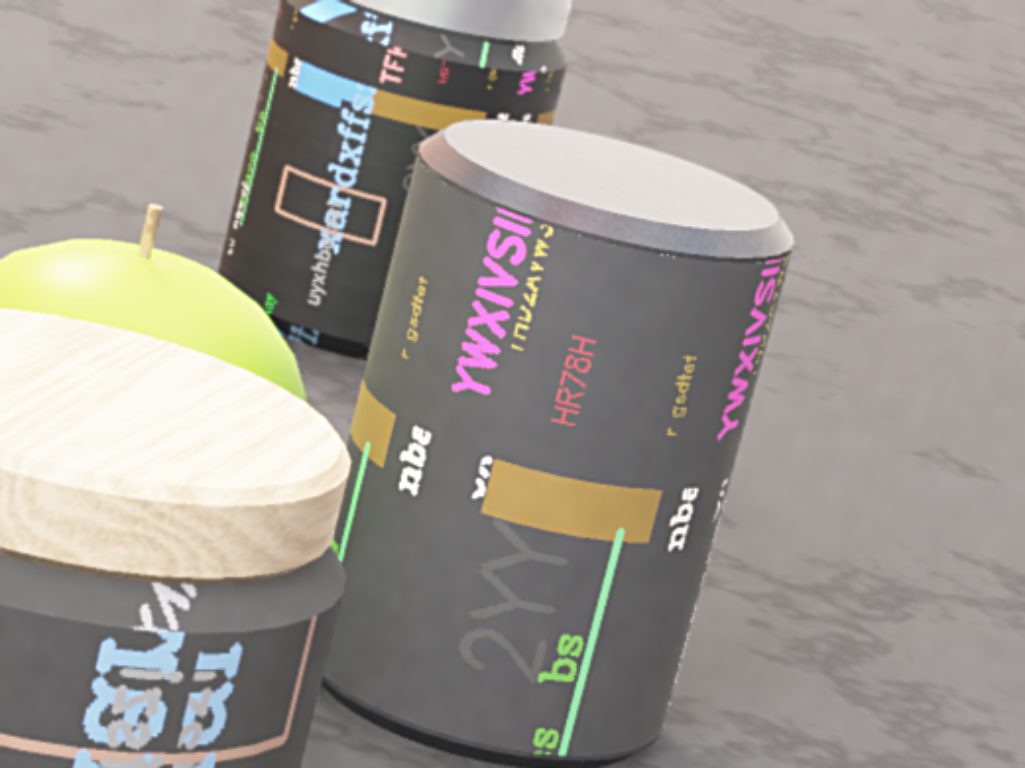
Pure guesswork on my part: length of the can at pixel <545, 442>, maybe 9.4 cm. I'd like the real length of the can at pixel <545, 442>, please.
12.5 cm
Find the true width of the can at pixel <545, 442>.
7.2 cm
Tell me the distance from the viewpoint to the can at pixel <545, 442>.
75.6 cm
